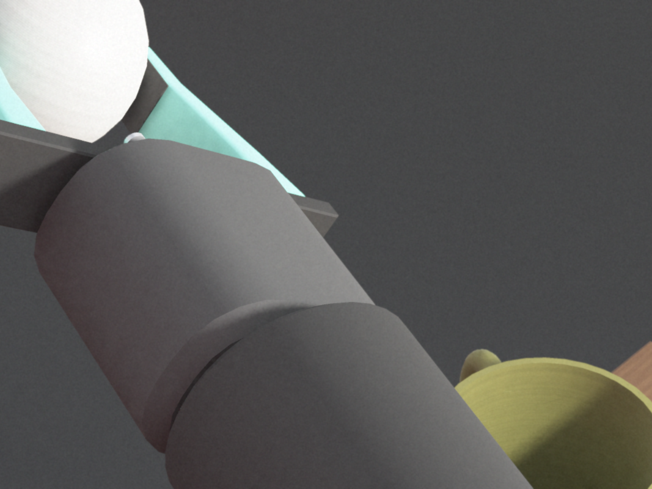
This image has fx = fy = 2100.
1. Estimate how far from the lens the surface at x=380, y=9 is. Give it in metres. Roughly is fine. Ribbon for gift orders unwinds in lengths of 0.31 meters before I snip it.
2.35
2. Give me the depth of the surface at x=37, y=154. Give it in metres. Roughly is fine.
0.45
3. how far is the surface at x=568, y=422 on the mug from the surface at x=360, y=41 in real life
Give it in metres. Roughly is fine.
1.47
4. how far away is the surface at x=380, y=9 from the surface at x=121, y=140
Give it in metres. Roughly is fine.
0.37
